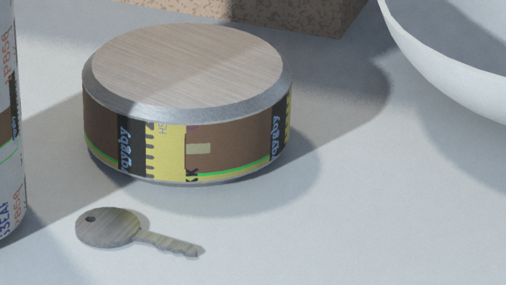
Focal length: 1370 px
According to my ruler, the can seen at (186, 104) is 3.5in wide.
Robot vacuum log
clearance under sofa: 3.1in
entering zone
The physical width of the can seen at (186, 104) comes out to 3.5in.
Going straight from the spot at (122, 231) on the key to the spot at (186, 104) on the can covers 2.4in.
